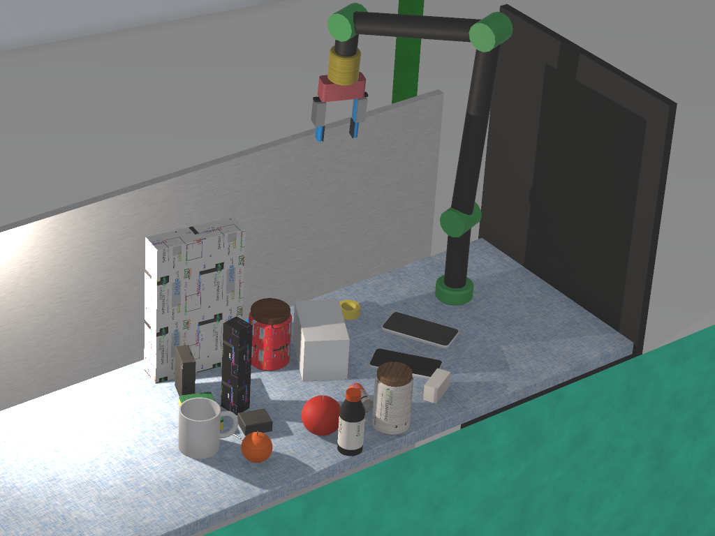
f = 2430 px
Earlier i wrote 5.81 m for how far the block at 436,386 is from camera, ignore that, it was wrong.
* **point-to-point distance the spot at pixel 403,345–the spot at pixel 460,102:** 2.9 m
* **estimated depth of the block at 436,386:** 4.89 m
